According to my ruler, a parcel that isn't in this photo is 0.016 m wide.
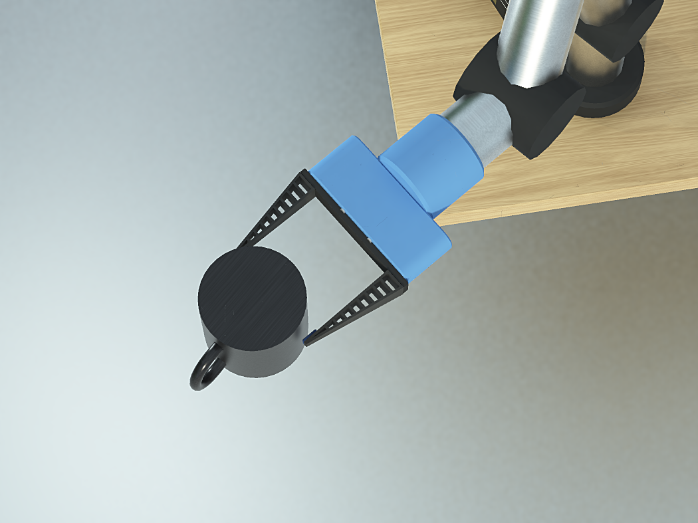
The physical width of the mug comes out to 0.09 m.
